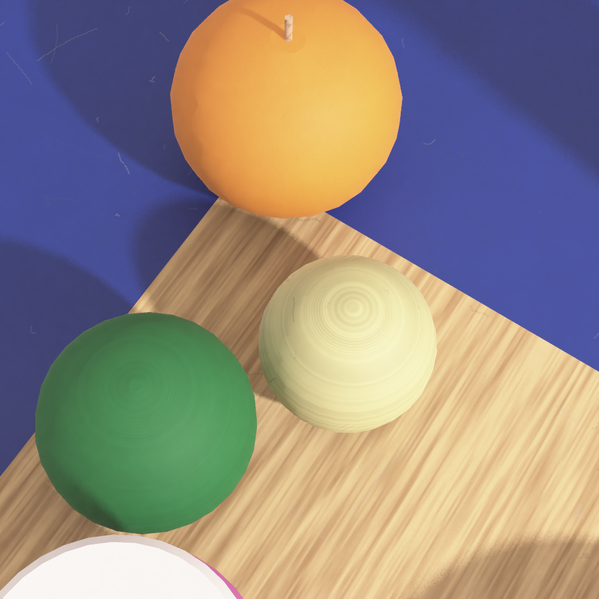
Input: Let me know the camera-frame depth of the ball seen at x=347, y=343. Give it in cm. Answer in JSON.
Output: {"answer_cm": 33.2}
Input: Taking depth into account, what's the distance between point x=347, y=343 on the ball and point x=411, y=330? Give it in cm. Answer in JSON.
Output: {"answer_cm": 2.1}
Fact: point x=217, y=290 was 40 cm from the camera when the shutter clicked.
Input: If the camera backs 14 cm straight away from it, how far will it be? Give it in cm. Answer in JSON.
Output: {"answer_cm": 54}
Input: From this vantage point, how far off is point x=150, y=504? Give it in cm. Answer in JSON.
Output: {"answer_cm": 31.9}
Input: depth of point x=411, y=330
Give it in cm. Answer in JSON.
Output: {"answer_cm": 34.1}
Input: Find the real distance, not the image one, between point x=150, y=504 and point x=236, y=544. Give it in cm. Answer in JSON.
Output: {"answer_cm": 5.5}
